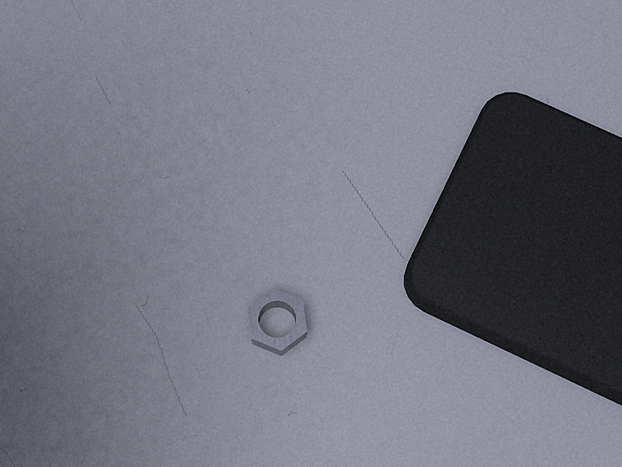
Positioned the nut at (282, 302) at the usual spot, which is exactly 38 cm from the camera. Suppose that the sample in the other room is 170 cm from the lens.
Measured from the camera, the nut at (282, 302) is 38 cm away.
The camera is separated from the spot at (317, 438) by 38 cm.
